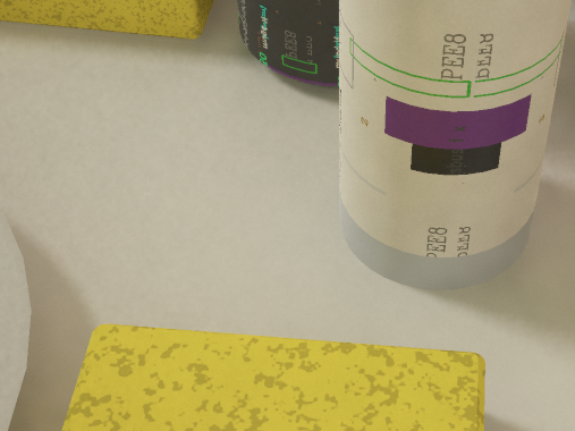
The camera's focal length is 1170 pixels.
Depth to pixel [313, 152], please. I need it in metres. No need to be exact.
That's 0.39m.

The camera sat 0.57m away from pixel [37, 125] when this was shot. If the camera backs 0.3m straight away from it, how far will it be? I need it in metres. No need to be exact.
That comes to 0.87m.

